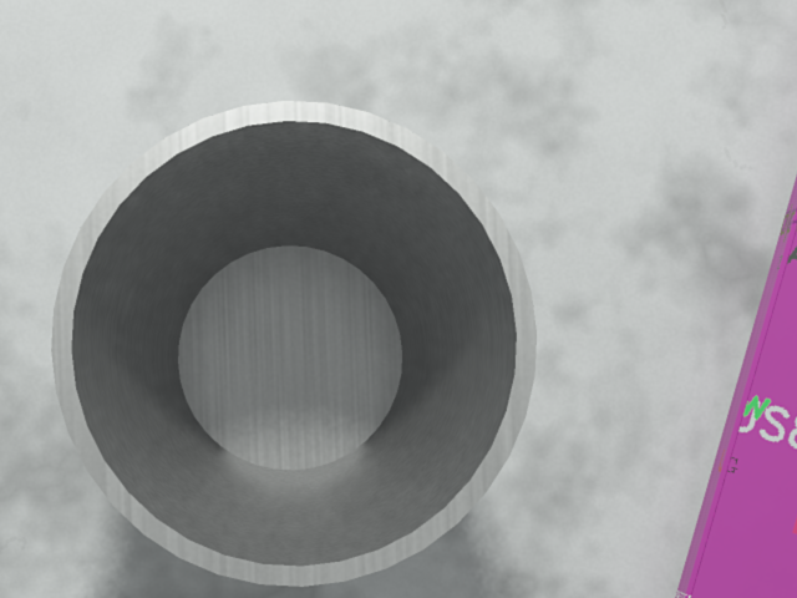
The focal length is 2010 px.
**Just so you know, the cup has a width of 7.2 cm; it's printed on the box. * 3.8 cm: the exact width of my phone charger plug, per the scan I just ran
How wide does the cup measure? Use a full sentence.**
The width of the cup is 7.2 cm.

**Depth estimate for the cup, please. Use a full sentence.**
Relative to the camera, the cup sits at a depth of 40 cm.

